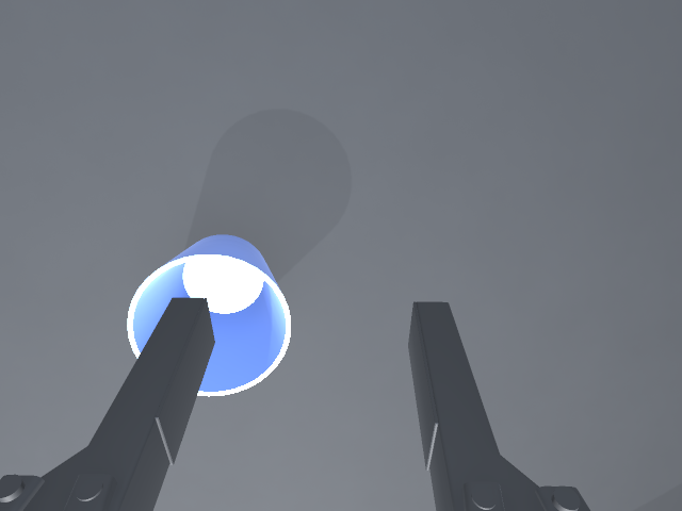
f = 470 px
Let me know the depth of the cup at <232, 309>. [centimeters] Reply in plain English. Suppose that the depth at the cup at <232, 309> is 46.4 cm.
Relative to the camera, the cup at <232, 309> sits at a depth of 46.4 centimetres.
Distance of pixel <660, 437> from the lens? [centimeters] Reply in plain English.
Pixel <660, 437> sits 61.8 centimetres from the camera.
